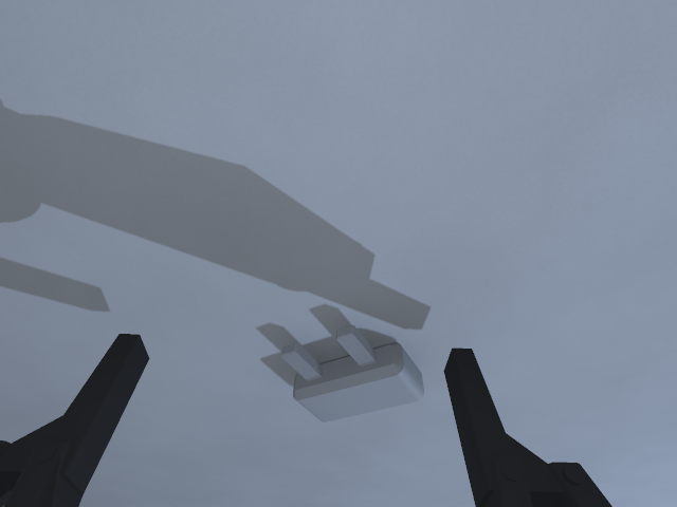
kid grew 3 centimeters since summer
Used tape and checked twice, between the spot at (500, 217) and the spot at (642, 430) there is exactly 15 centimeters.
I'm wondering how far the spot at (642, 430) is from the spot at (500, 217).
It's 15 centimeters.

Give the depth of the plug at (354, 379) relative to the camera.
That's 13.3 centimeters.

